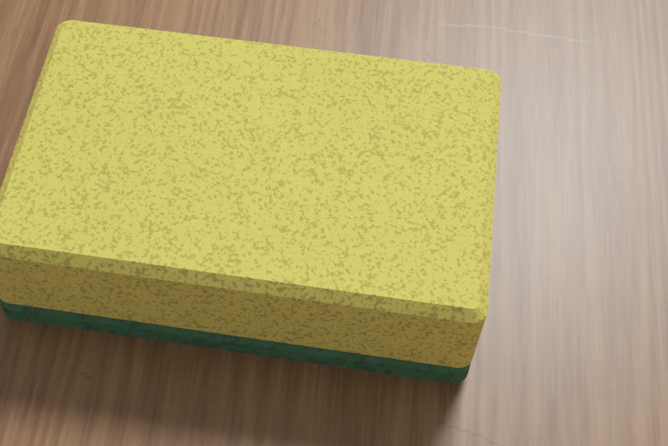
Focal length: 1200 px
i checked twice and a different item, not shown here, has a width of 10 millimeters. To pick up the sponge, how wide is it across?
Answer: The sponge: about 70 millimeters.
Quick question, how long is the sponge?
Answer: I make the sponge about 101 millimeters.
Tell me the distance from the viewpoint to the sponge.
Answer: It's about 247 millimeters away.
